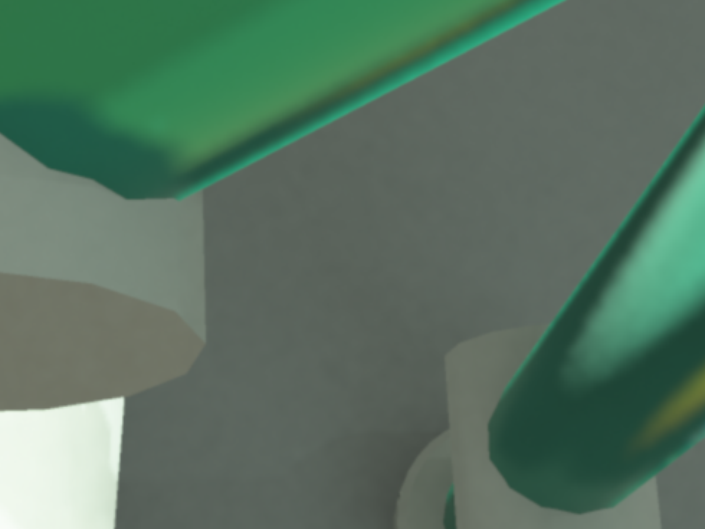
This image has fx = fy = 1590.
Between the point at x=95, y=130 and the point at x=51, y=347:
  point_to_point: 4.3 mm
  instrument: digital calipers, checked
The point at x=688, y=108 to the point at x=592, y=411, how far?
Around 38.6 cm.
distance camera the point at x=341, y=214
Around 75.5 cm.
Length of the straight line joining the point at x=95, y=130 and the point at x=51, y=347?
It looks closer to 4.3 cm, so I'd double-check that 4.3 mm.
